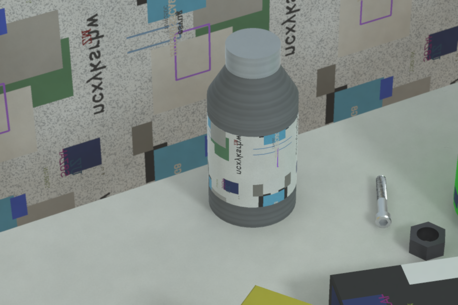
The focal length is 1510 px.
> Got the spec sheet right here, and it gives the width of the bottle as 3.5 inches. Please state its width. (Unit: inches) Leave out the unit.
3.5
